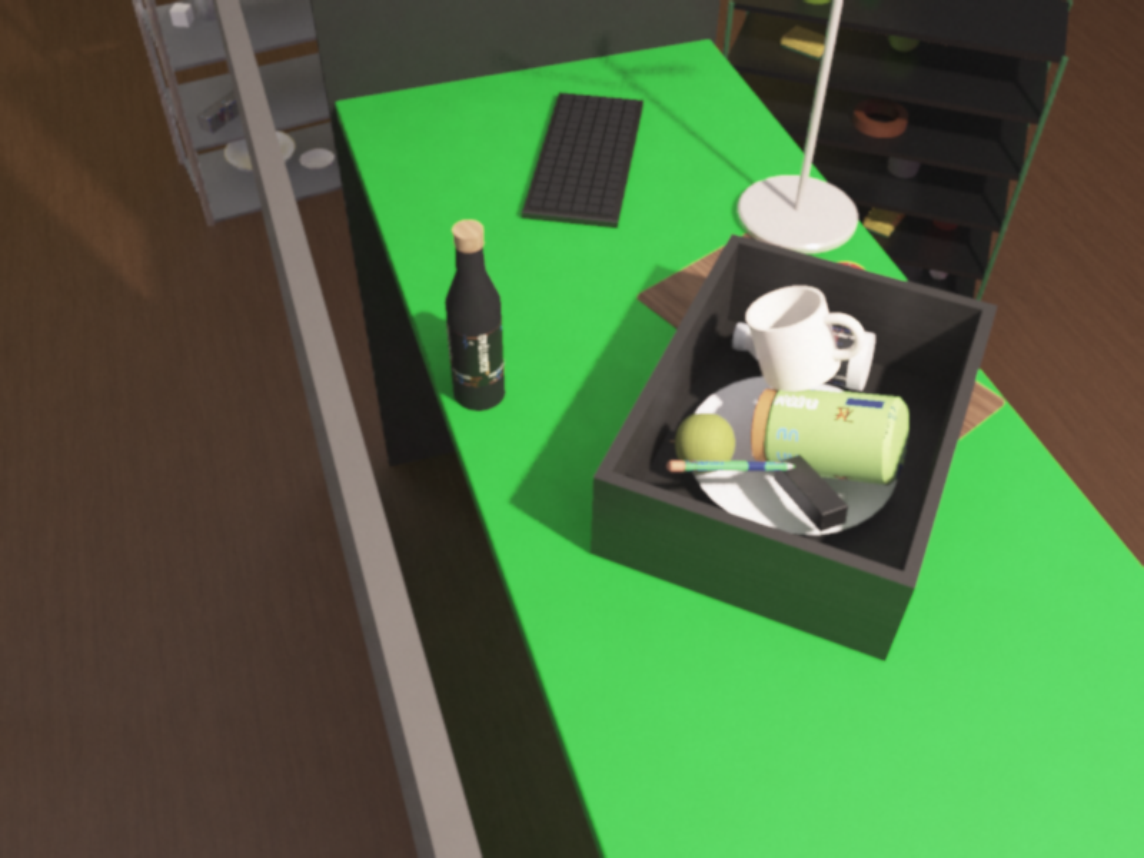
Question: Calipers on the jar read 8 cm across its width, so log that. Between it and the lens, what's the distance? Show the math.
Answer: Physical span: about 8.0 cm (your figure)
Endpoints: (823, 475), (835, 393)
Span in pixels = sqrt((835 - 823)^2 + (475 - 393)^2) = 83 px
Focal length: about 1130 px
Distance = focal length * physical span / span in pixels = 1130 * 8.0 / 83 = 108.9 cm
